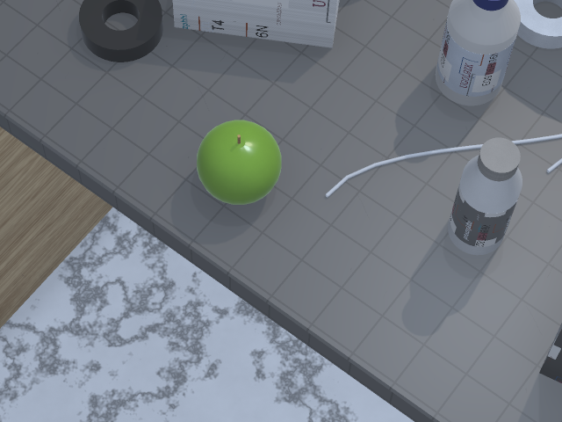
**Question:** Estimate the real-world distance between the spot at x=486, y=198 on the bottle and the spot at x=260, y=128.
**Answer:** Roughly 19.1 centimetres in a straight line.

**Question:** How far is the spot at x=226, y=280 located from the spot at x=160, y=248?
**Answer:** Just about 86.9 centimetres.

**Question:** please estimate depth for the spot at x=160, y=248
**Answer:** Estimated at 200.7 centimetres.

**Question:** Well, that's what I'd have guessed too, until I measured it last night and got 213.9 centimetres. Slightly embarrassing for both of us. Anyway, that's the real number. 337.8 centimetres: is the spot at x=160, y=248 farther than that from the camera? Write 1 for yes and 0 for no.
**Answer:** 0

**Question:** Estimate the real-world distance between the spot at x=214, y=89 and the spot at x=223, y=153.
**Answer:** It comes to 12.3 centimetres.

